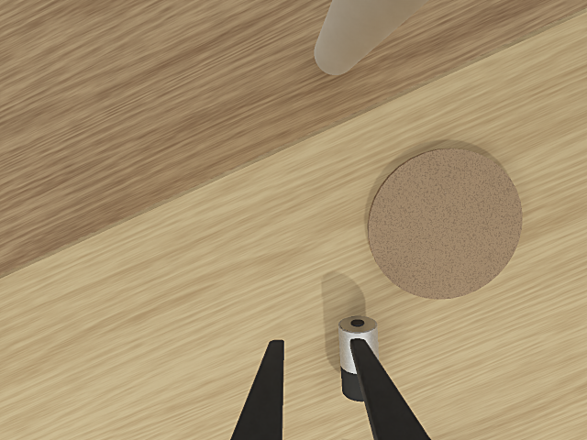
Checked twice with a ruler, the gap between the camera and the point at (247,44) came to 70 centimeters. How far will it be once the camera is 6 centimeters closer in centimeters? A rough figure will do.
64 centimeters

